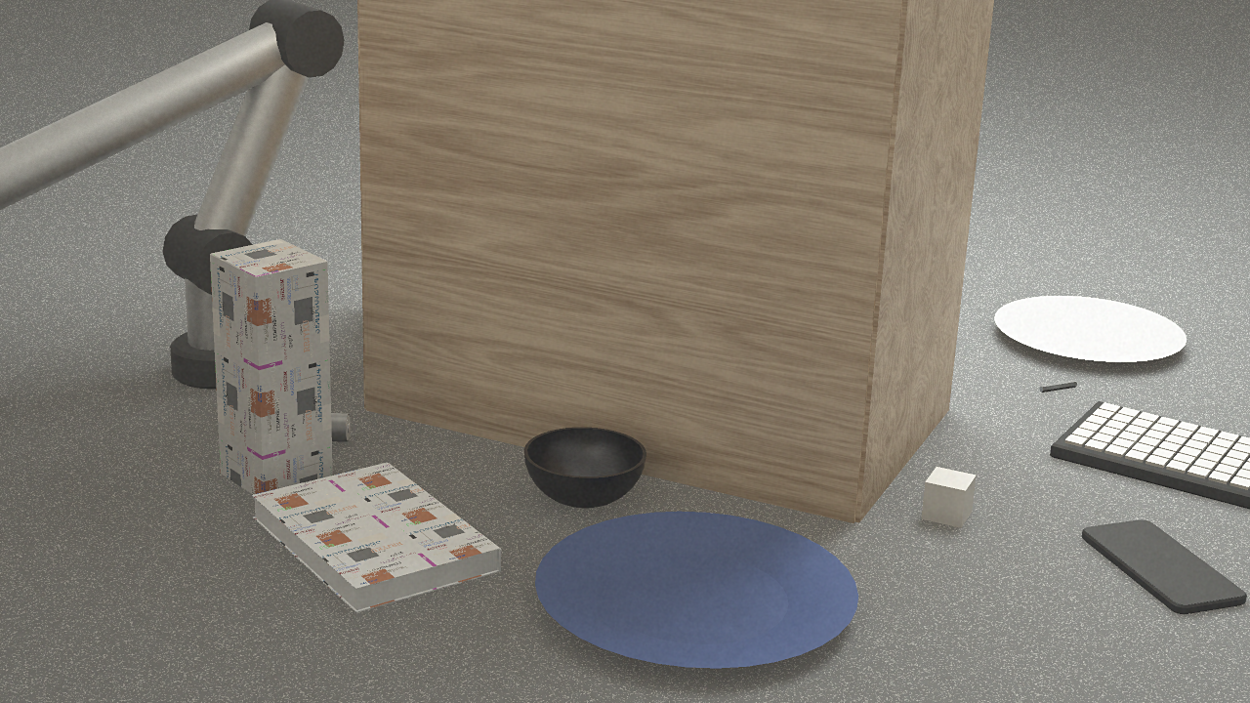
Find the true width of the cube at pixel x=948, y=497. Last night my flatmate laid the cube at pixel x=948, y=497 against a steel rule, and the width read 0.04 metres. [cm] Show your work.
Actual size = 4.0 cm, as given
No estimate is needed, so the answer is 4.0 cm.
